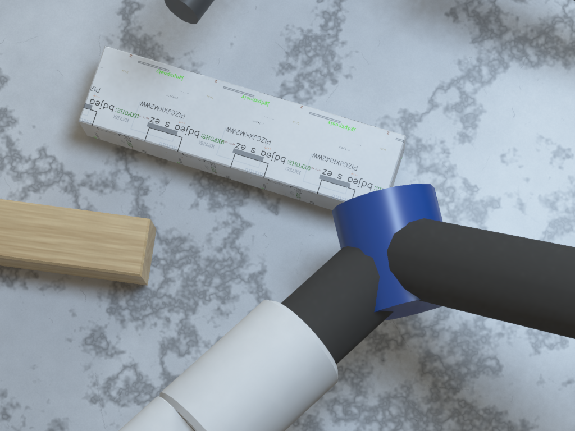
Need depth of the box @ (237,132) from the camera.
108.9cm
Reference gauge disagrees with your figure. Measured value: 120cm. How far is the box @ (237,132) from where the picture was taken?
120cm
